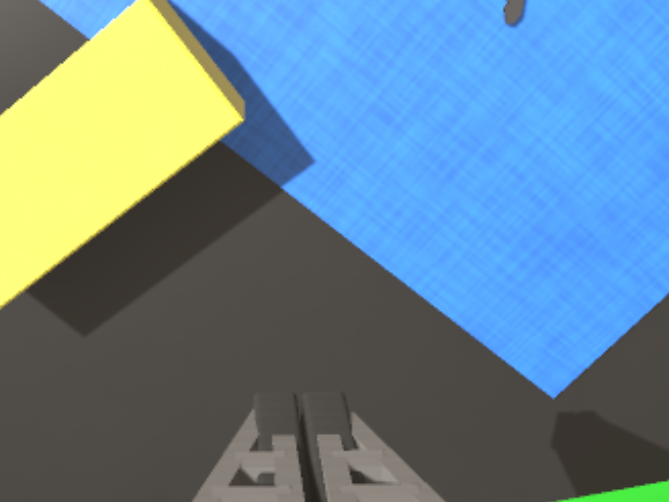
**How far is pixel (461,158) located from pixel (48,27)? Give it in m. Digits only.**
0.149

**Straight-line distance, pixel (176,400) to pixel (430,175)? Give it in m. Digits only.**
0.134

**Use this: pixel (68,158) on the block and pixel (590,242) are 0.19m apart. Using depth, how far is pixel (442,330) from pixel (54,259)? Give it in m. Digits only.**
0.151

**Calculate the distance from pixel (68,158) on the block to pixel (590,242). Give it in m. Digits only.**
0.19

